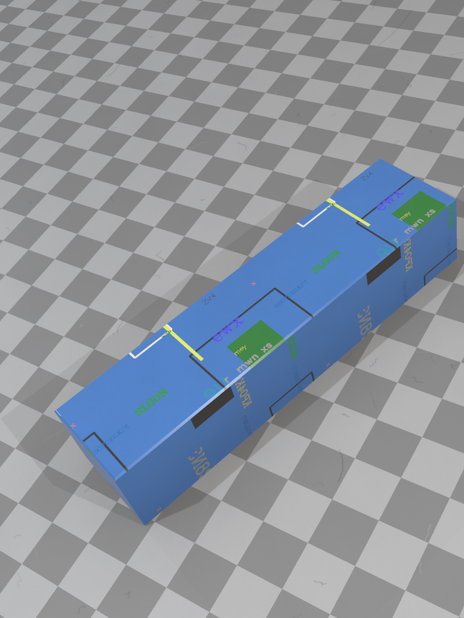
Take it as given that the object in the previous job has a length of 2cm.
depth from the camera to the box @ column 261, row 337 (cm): 33
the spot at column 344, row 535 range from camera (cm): 31.2
